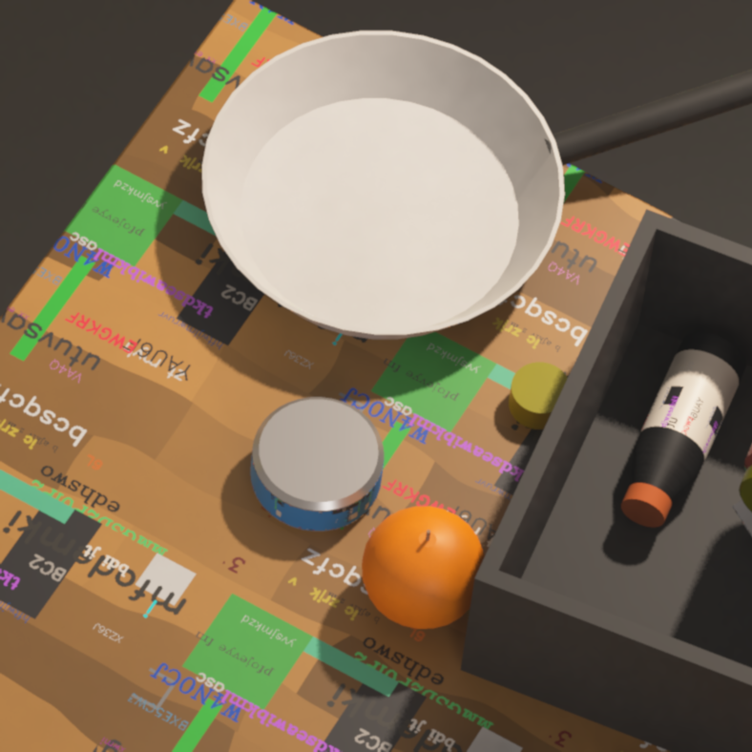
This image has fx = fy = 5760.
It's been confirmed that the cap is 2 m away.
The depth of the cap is 2 m.
